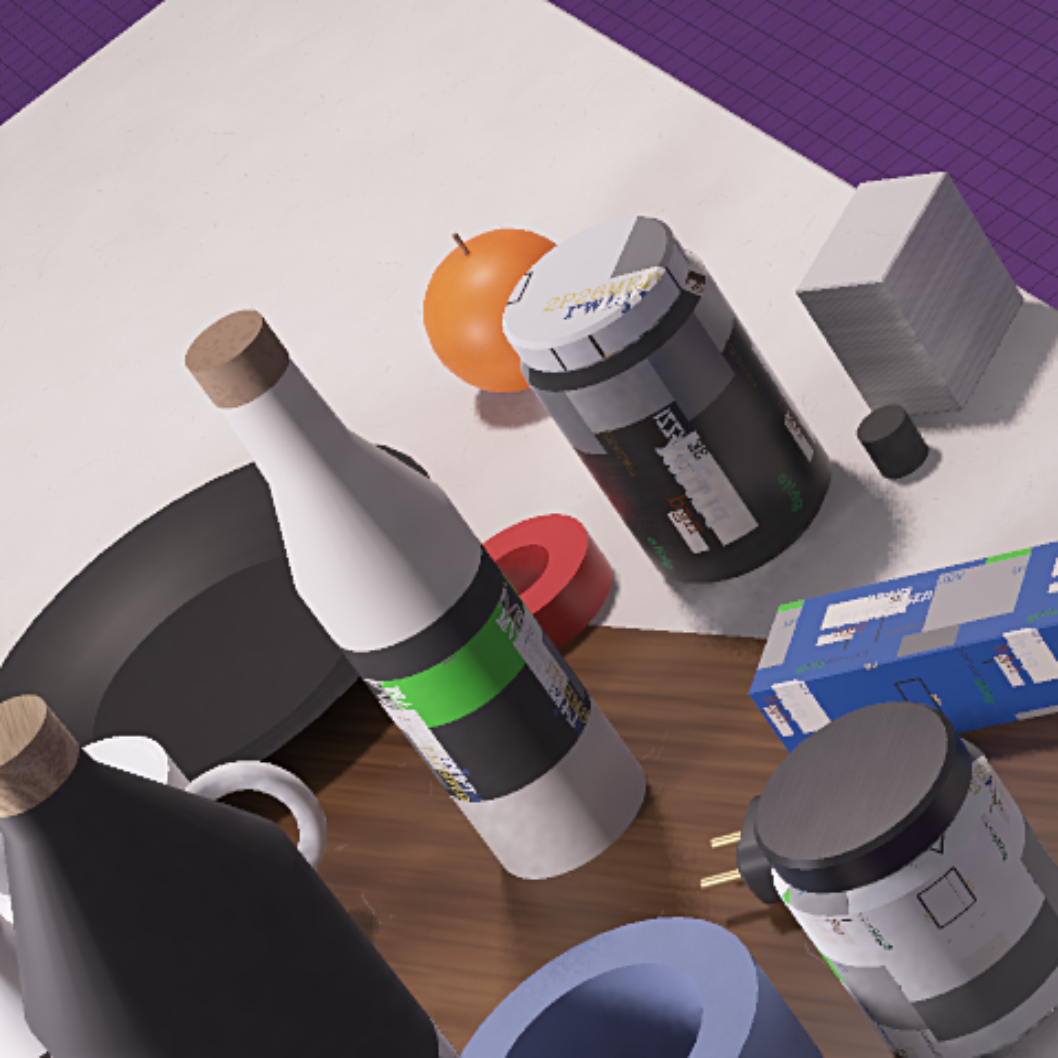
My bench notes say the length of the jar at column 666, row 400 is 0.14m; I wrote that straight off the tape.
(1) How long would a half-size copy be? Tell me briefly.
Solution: That would be 0.07m.
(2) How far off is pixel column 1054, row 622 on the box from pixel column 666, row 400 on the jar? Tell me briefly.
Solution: I get 0.21m.
